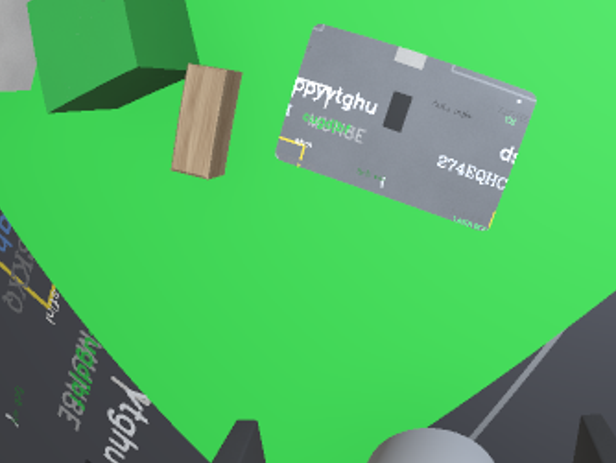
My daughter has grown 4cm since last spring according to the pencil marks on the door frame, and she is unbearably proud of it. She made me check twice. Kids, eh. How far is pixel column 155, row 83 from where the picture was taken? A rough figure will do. Approximately 21cm
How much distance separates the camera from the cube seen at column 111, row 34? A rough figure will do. Approximately 17cm
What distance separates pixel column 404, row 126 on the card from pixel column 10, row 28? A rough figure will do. Approximately 18cm
